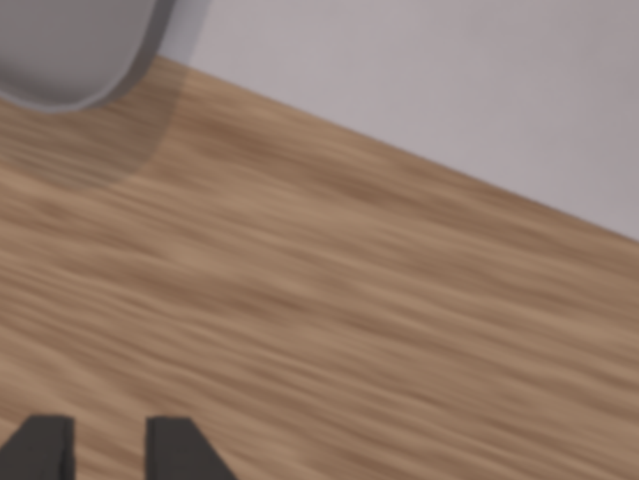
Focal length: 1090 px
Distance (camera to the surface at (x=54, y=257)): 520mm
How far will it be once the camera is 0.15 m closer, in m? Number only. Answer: 0.37
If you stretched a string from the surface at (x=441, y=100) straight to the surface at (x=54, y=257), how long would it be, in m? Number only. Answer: 0.196
